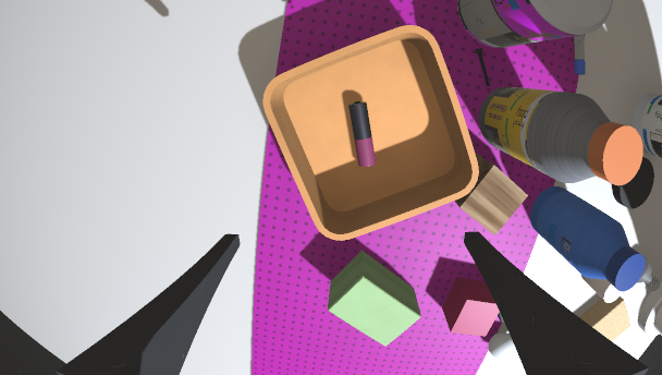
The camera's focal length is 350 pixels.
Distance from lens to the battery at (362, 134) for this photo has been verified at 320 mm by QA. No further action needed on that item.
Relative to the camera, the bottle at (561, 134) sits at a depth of 190 mm.
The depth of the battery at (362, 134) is 320 mm.
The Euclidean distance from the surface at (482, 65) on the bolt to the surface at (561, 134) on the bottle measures 145 mm.
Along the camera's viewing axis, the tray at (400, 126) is 332 mm out.
